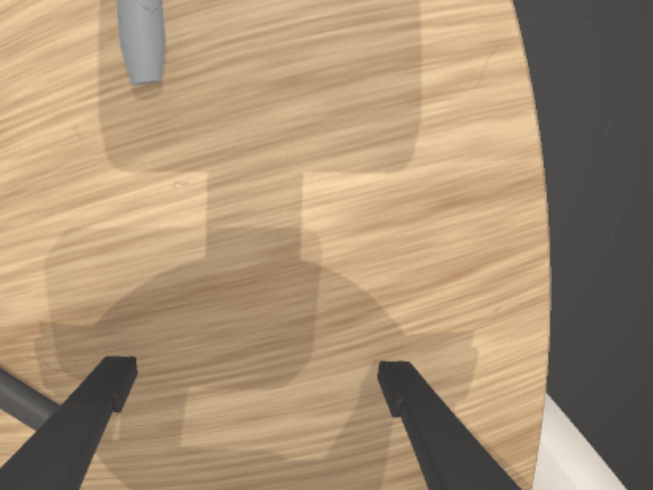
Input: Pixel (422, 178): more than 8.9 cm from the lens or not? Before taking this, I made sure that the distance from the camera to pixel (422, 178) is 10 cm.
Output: yep
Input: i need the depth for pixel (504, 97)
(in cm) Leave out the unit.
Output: 9.7
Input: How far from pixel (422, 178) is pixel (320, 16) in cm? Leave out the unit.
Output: 4.2
